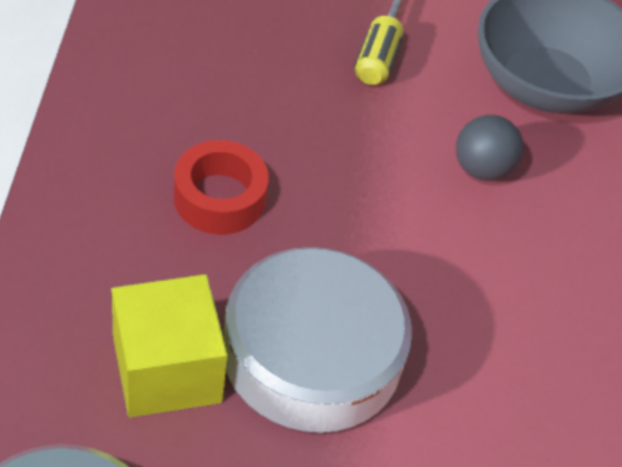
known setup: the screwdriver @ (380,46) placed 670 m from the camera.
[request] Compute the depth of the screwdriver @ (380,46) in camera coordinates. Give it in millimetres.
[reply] 670 m can't be right. It looks like about 667 mm.
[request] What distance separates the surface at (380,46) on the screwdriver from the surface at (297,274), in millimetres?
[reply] 181 mm
